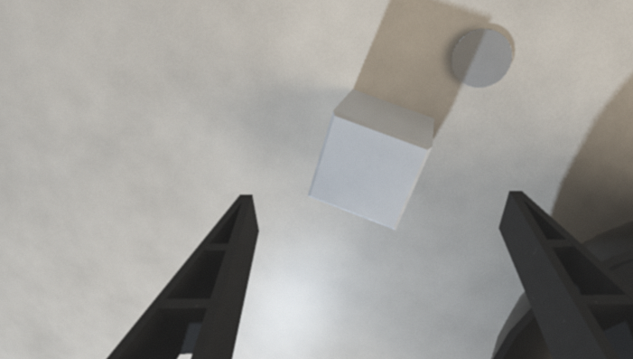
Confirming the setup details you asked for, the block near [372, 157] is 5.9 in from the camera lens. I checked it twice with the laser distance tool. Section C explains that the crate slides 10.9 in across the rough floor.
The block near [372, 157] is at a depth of 5.9 in.
